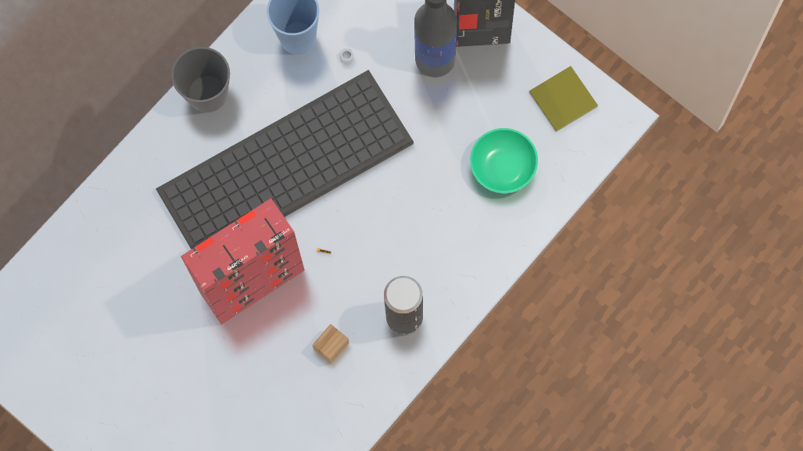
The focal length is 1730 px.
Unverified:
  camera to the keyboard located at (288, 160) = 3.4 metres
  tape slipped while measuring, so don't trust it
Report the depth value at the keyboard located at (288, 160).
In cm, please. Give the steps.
Actual span ≈ 35.6 cm
Edges: (177, 226), (391, 107)
Apparent span = √((391 − 177)² + (226 − 107)²) = 245 px
Depth = focal length × actual span / apparent span = 1730 × 35.6 / 245 = 251.4 cm
